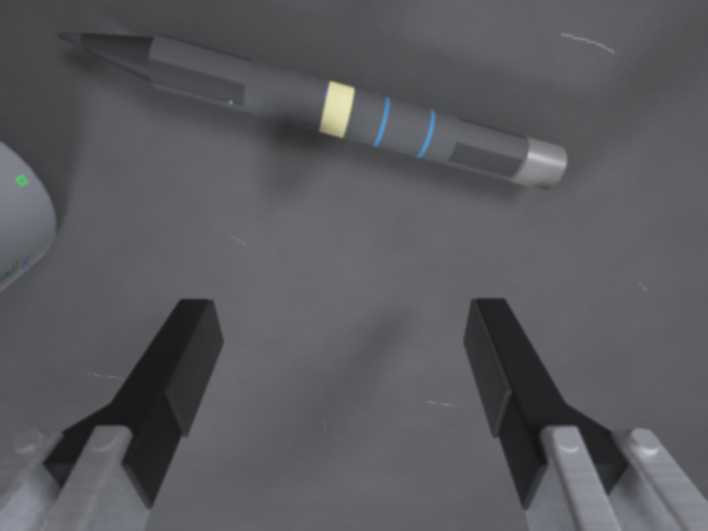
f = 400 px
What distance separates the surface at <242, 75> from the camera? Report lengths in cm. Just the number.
10.1
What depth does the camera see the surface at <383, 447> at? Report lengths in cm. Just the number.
21.1
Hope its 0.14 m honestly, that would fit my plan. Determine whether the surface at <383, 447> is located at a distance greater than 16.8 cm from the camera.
yes
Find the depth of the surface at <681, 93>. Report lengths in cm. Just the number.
11.6
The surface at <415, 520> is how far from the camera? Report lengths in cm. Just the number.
25.6
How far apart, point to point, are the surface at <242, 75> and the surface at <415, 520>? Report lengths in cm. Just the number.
26.9
